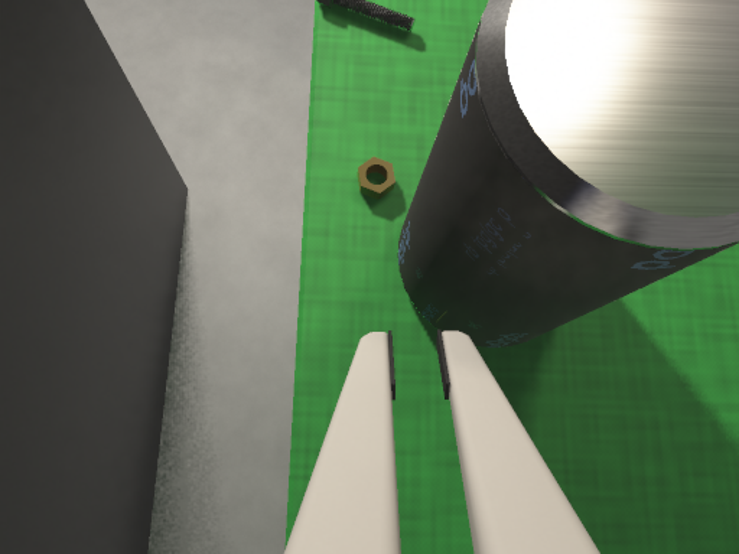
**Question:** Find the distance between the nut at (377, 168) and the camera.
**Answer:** It's about 22.2 cm away.

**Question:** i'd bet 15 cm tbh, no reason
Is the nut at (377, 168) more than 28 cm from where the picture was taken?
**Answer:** no

